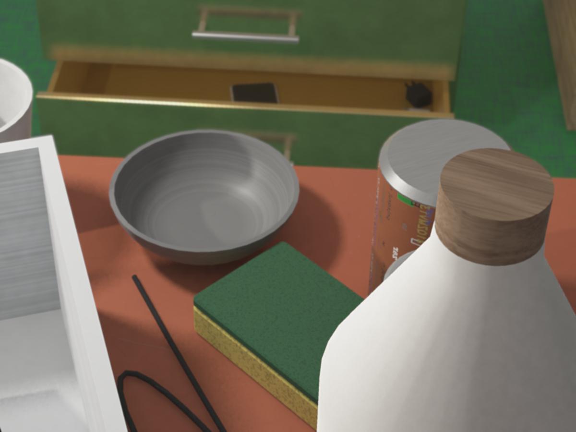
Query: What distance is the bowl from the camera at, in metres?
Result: 0.805 meters
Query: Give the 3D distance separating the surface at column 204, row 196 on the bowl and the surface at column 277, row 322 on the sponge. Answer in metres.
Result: 0.141 meters
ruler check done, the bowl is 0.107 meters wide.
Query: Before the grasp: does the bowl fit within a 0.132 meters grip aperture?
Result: Yes
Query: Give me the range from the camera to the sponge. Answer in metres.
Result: 0.666 meters
